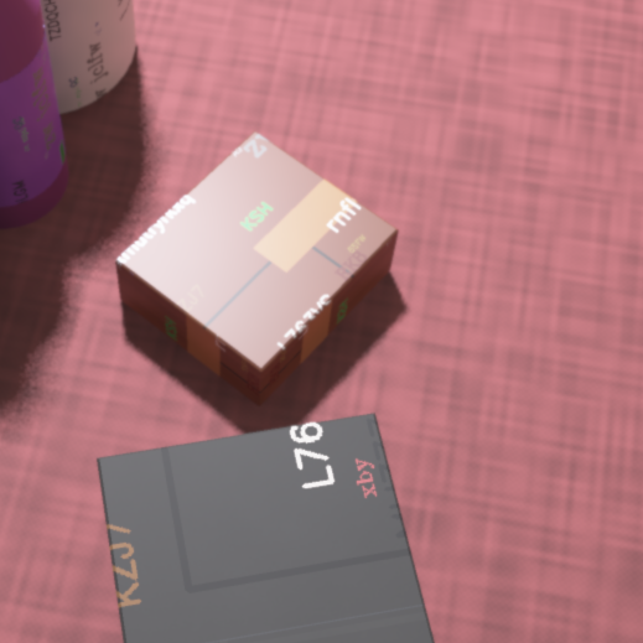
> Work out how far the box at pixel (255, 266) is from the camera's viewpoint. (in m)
Around 0.481 metres
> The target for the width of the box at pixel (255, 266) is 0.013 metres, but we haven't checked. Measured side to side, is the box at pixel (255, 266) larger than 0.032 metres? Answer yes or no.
Yes
